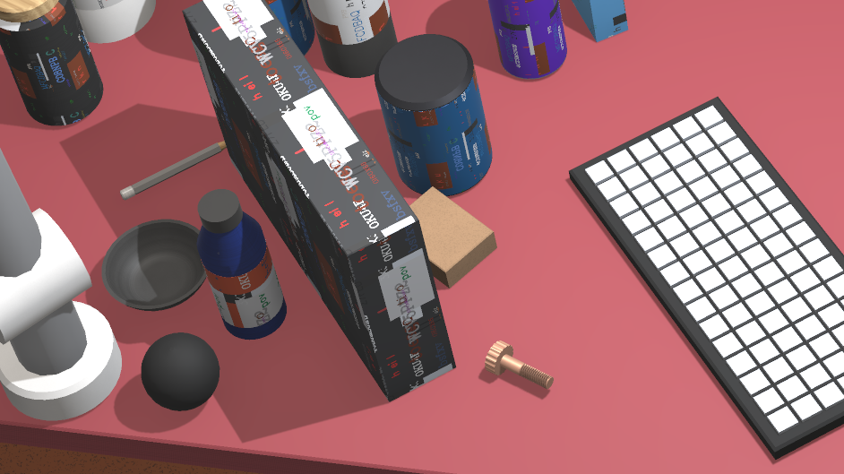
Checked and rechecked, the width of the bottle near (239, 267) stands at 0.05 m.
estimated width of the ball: 0.06 m
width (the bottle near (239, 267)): 0.05 m
